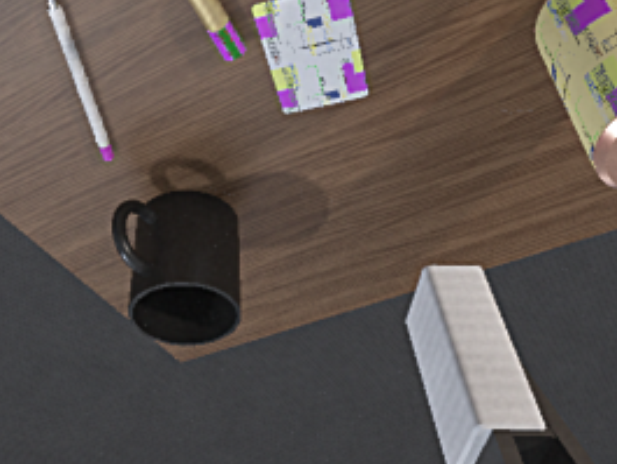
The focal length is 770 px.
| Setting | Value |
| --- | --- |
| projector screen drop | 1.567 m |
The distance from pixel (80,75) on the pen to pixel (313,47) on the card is 0.142 m.
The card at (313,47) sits 0.463 m from the camera.
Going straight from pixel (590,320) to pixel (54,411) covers 1.812 m.
